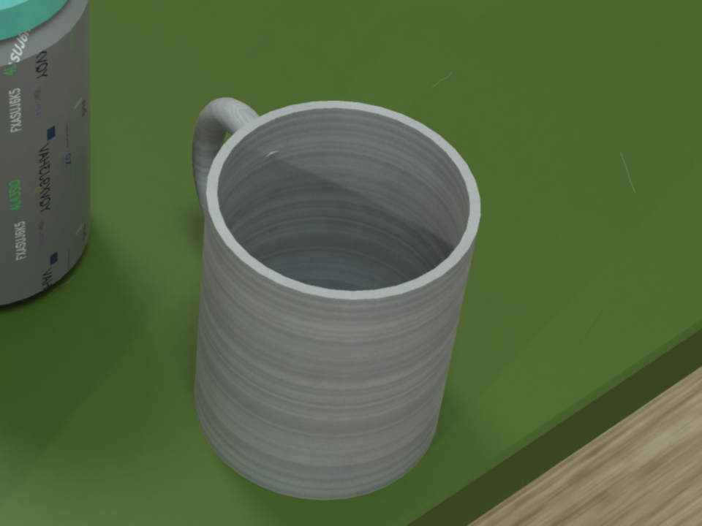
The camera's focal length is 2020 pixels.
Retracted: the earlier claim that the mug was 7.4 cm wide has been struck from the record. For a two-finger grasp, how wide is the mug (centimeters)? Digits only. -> 7.5
